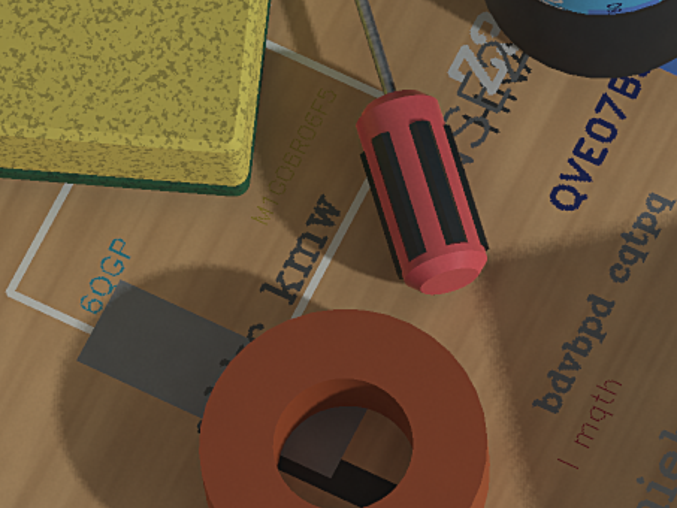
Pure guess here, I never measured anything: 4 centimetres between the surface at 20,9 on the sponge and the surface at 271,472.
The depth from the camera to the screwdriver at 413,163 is 196 centimetres.
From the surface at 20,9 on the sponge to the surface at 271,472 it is 12 centimetres.
